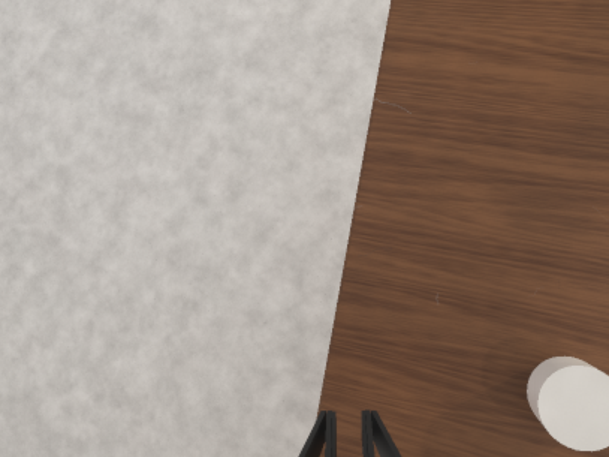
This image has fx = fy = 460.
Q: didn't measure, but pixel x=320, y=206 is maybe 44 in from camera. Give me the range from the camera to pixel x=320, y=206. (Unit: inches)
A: 48.3
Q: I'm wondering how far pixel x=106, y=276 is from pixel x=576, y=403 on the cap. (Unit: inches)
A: 53.1
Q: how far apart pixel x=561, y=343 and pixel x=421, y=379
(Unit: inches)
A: 2.9
